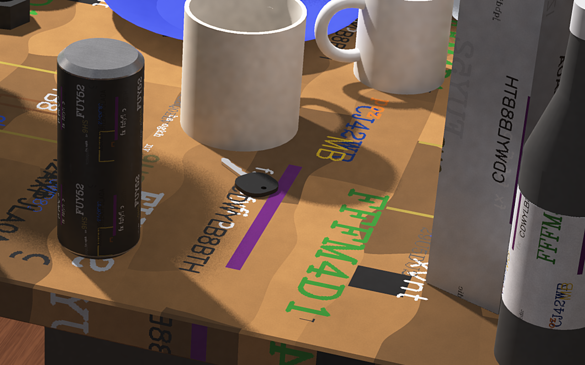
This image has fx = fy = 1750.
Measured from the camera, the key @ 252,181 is 120.7 cm away.
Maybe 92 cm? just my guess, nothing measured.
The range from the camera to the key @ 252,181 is 120.7 cm.
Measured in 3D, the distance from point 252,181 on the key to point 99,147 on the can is 16.6 cm.
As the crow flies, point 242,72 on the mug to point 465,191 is 22.3 cm.
